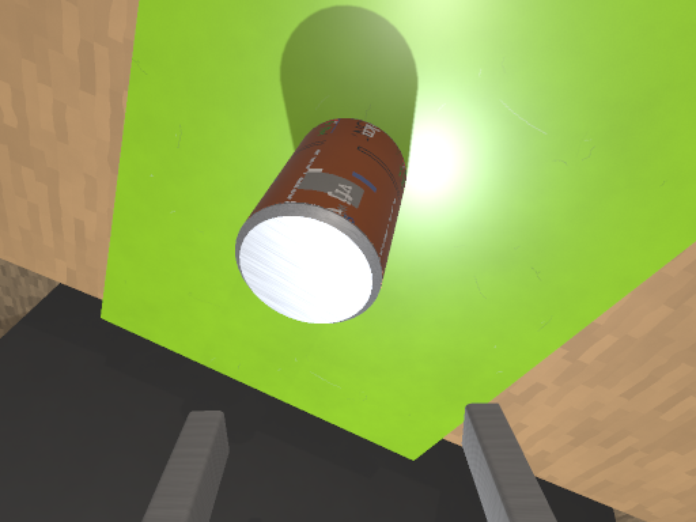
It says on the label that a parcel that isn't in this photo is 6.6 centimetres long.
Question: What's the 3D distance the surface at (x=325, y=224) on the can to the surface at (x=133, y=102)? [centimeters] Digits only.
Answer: 19.4

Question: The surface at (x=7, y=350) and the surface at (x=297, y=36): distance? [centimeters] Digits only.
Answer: 64.6

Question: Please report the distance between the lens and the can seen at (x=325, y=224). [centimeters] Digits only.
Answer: 20.2

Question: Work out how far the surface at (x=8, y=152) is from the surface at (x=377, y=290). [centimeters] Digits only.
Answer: 32.6

